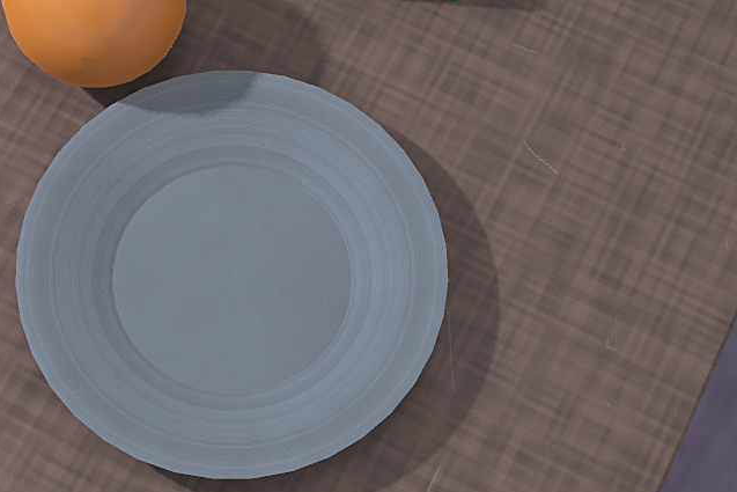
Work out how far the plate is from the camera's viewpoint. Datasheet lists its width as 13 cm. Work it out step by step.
Actual size = 13.0 cm (from the question)
Edges: (16, 274), (447, 274)
Size in pixels = 447 - 16 = 431 px
Focal length ≈ 1480 px
Distance from the camera = focal length × actual size / size in pixels = 1480 × 13.0 / 431 = 44.6 cm
